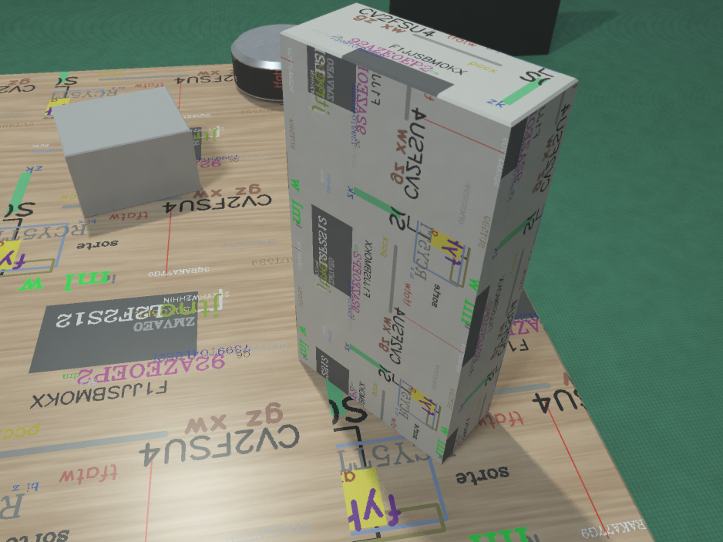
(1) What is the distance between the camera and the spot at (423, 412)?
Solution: 27cm
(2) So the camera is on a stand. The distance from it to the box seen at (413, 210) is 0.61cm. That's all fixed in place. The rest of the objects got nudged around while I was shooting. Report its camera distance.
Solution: It looks closer to 21.2cm, so I'd double-check that 0.61cm.
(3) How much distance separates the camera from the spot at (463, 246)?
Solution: 20.4cm
